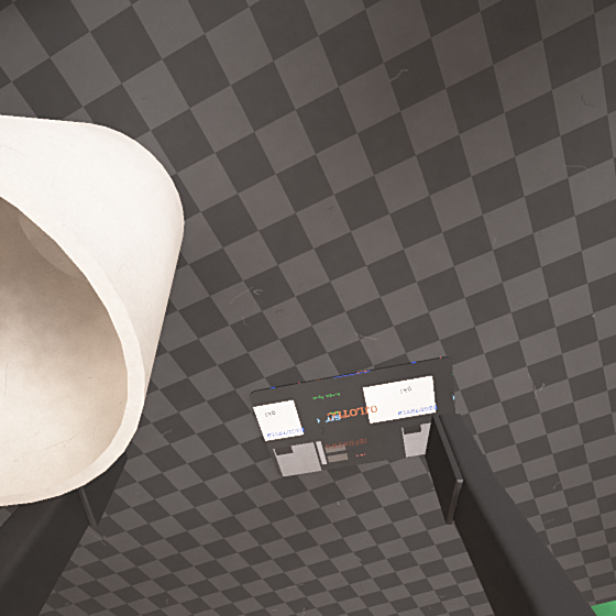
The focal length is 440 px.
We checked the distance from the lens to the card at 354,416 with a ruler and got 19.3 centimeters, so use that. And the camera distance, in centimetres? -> 19.3 centimeters
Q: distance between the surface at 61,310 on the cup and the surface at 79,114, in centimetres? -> roughly 6.1 centimeters
